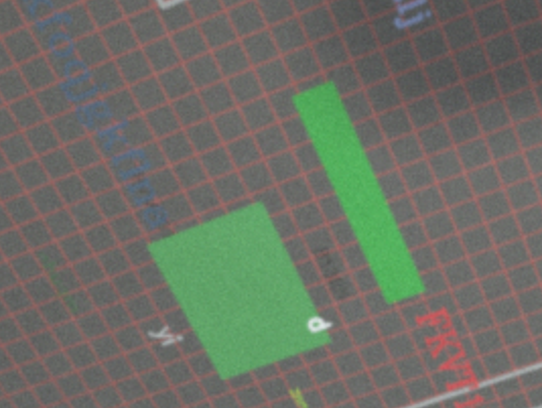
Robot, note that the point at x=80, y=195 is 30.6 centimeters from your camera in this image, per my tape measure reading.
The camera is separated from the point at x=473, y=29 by 27.5 centimeters.
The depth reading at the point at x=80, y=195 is 30.6 centimeters.
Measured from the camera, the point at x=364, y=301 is 31.3 centimeters away.
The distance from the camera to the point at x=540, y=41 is 27.5 centimeters.
